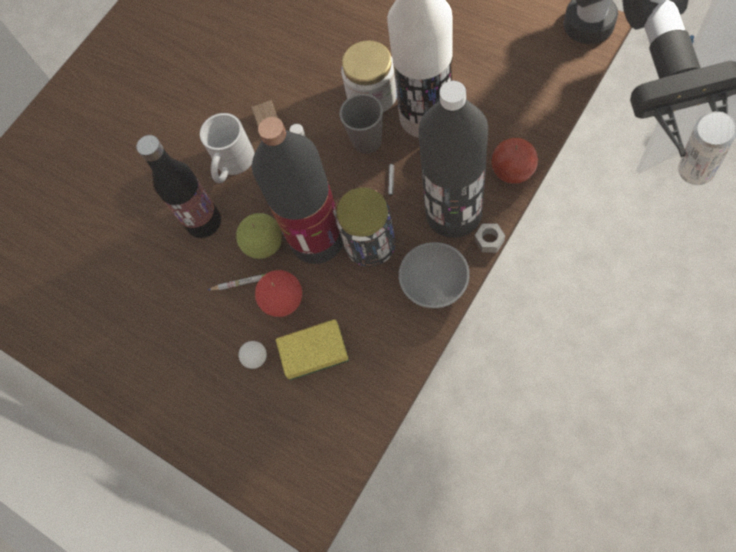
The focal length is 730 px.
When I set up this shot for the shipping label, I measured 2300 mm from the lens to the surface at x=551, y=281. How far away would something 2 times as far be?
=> 4600 mm
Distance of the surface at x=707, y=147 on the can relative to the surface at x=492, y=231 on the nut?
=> 355 mm
